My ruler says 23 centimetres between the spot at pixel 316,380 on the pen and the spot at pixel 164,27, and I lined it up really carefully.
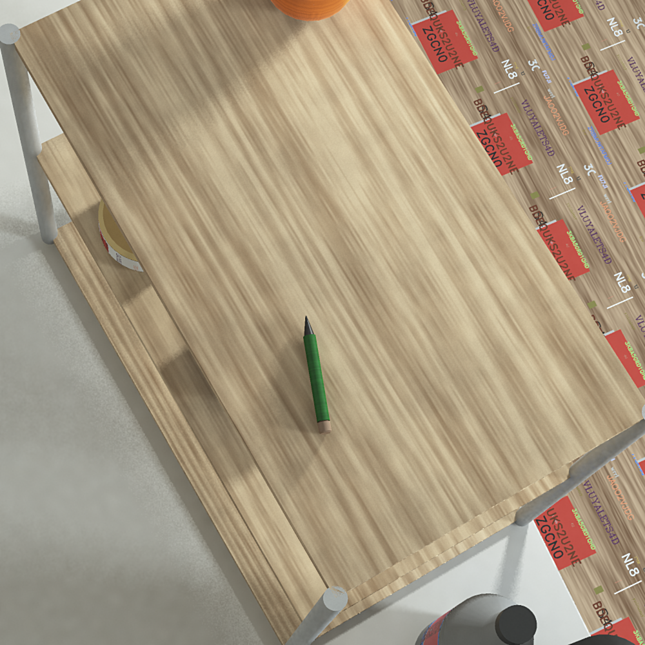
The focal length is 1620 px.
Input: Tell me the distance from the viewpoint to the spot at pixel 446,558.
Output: 121.5 centimetres.
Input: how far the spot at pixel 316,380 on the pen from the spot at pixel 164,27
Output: 23 centimetres.
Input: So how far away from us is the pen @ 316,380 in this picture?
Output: 88.4 centimetres.
